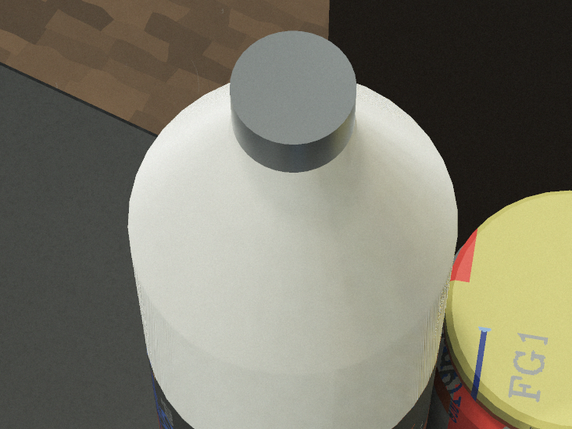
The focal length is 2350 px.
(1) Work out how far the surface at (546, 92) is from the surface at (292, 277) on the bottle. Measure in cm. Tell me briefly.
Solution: It's about 89 cm.
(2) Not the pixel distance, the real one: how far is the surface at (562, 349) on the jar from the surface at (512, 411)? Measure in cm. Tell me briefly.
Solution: I get 2.5 cm.
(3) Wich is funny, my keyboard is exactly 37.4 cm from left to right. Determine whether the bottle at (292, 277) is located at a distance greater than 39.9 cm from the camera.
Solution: Yep
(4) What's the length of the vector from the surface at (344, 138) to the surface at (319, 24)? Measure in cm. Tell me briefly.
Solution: About 136.4 cm.
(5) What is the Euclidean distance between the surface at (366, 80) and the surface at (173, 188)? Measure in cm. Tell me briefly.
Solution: My estimate is 97.1 cm.
